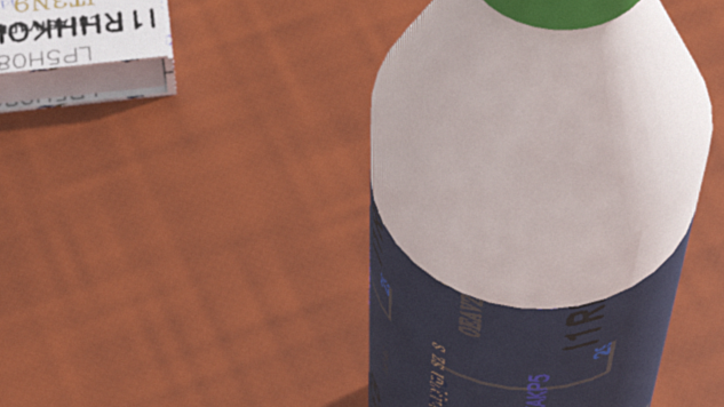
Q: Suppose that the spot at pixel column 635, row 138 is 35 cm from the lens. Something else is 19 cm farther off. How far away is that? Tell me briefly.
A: That comes to 54 cm.
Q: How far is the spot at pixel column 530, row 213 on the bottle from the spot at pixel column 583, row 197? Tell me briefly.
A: Straight line: 0.9 cm.
